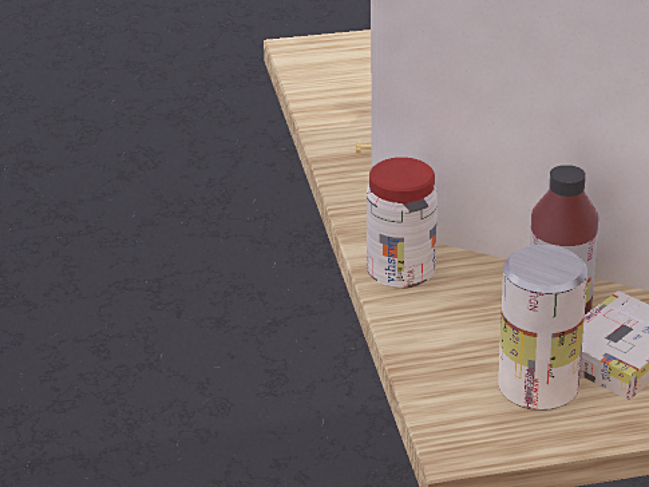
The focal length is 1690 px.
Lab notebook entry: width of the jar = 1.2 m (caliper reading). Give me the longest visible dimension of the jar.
0.12 m.
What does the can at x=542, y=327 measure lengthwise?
0.13 m.
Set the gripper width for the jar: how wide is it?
Roughly 0.06 m. The 1.2 m figure must have the wrong number or unit.
